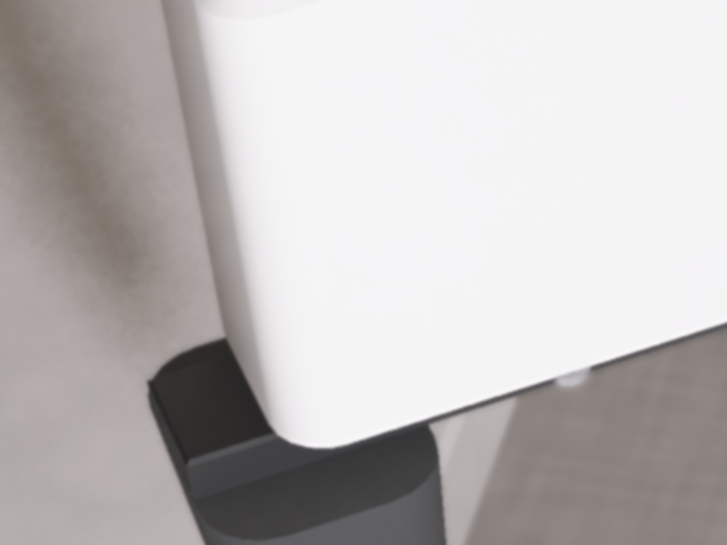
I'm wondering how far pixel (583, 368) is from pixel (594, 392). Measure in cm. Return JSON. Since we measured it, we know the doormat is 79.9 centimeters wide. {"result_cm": 124.2}
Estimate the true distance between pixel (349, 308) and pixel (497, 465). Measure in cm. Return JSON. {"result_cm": 124}
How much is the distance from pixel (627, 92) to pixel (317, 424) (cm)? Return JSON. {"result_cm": 5}
